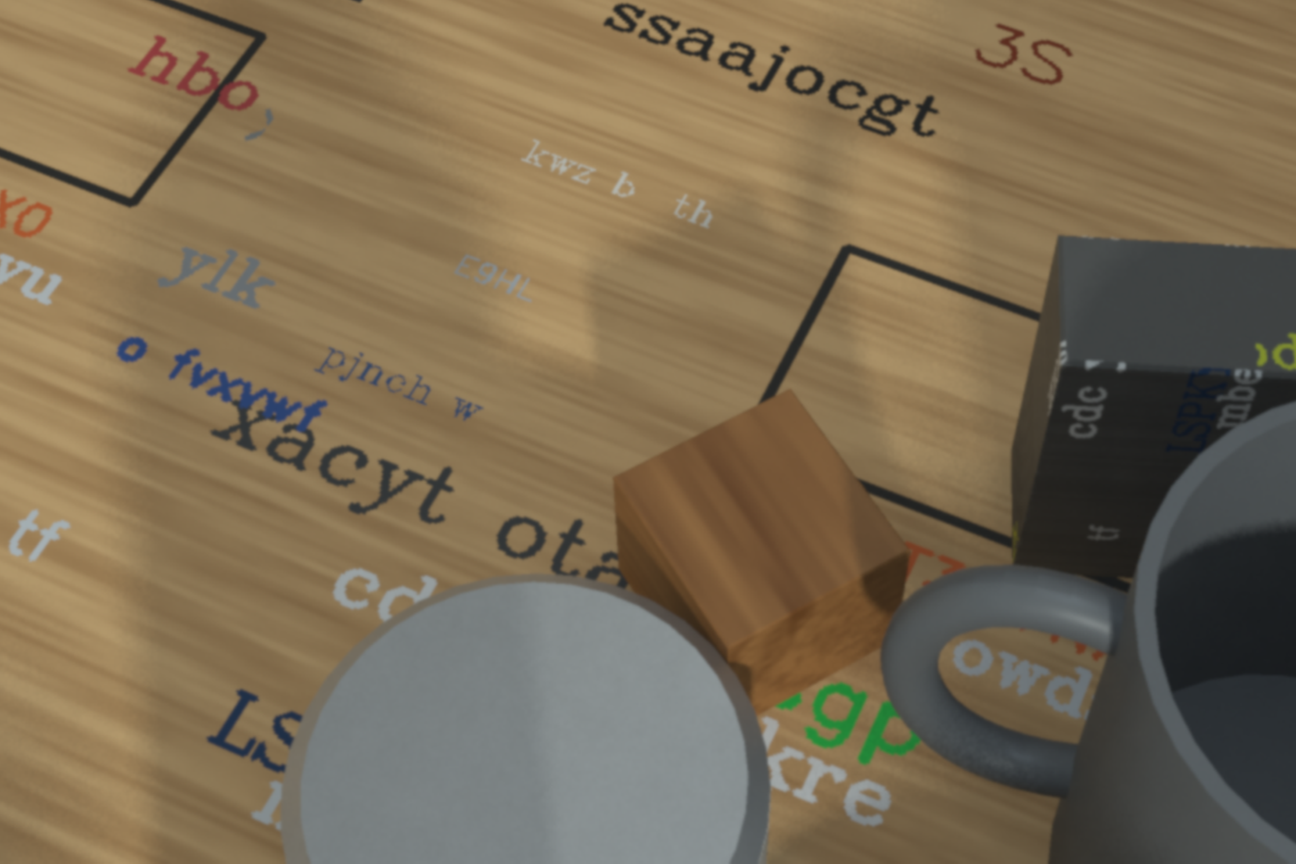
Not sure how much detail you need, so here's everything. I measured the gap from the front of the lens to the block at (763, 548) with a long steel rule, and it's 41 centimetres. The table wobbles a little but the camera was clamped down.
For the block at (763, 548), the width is 4.3 centimetres.
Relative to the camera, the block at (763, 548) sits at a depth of 41 centimetres.
